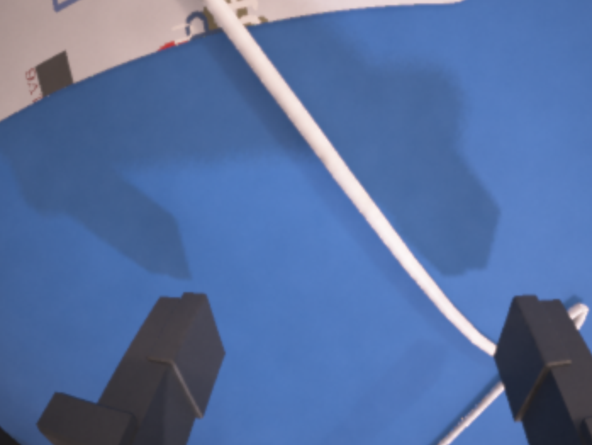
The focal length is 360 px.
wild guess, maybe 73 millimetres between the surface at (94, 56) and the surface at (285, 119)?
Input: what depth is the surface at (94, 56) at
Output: 88 millimetres.
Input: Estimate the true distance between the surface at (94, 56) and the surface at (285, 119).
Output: 61 millimetres.
